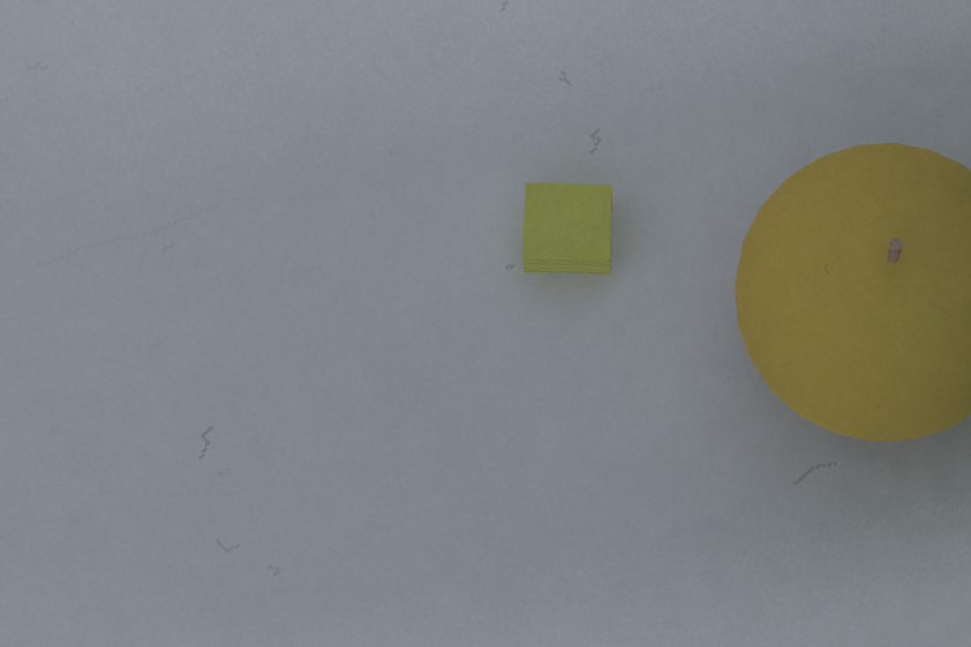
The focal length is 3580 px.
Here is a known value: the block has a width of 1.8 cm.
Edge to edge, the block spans 1.8 cm.
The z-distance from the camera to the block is 74.5 cm.
